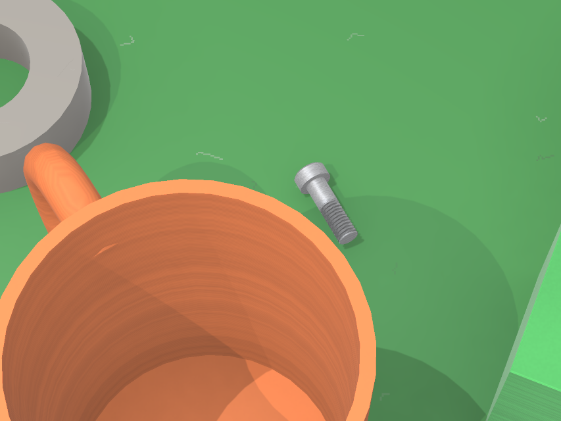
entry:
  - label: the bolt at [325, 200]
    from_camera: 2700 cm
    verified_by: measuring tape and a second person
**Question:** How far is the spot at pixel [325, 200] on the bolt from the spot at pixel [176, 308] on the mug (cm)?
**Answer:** 6.4 cm

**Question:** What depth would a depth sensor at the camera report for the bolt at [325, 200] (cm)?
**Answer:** About 34.3 cm, going by the photo. Is 2700 cm a typo?

